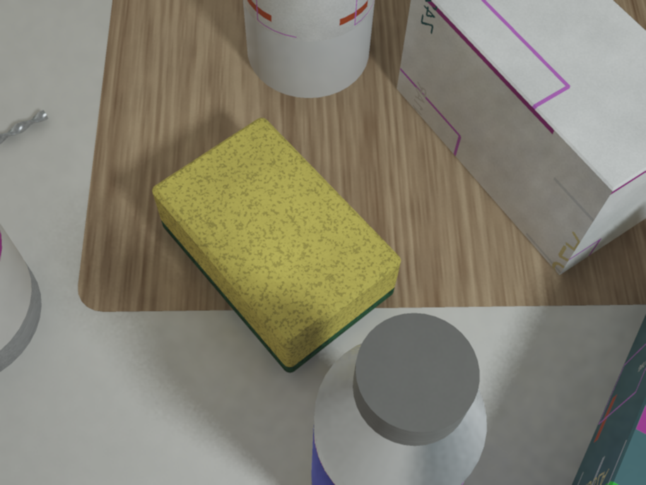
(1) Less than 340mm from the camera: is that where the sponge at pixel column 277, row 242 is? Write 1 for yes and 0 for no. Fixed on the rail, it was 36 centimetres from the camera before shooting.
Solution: 0.
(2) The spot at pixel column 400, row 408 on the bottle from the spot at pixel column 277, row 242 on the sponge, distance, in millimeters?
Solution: 154mm.
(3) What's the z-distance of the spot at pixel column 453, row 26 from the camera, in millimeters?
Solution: 365mm.
